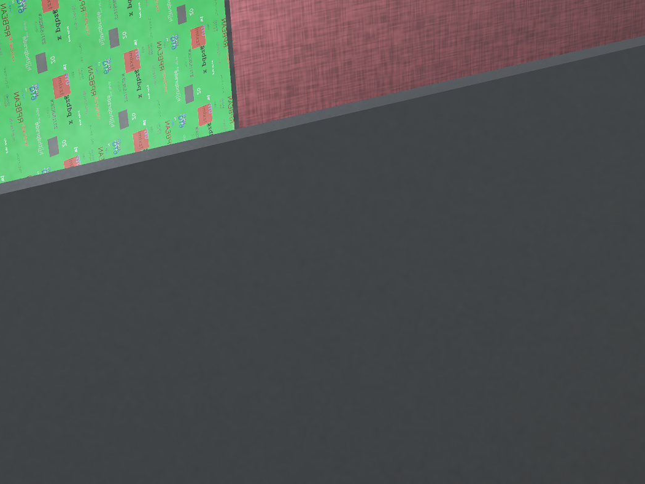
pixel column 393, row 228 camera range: 53 in.
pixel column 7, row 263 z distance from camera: 47 in.
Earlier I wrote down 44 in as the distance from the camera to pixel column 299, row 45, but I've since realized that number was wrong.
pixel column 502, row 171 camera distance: 54 in.
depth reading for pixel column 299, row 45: 95 in.
